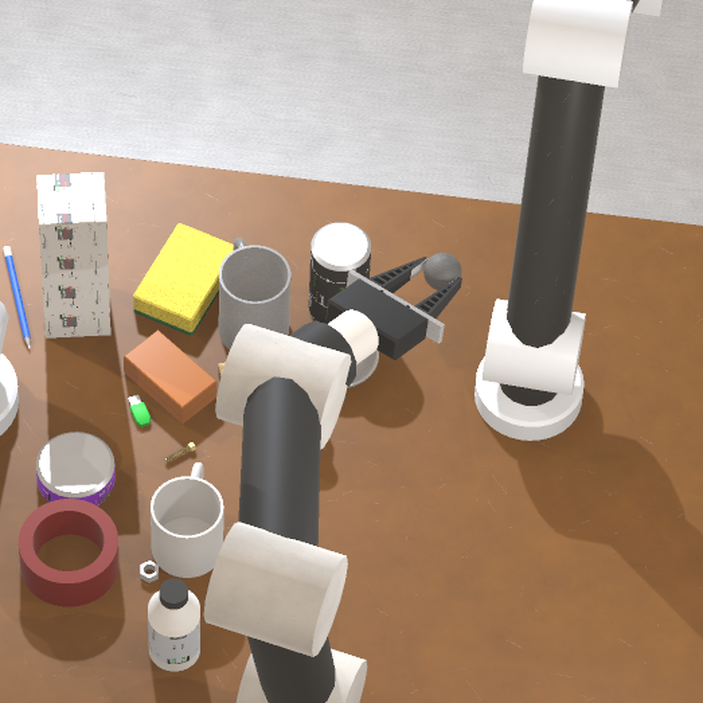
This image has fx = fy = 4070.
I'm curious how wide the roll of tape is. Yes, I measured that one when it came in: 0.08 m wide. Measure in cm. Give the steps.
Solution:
Real size = 8.0 cm (as stated)
No estimate is needed, so the answer is 8.0 cm.
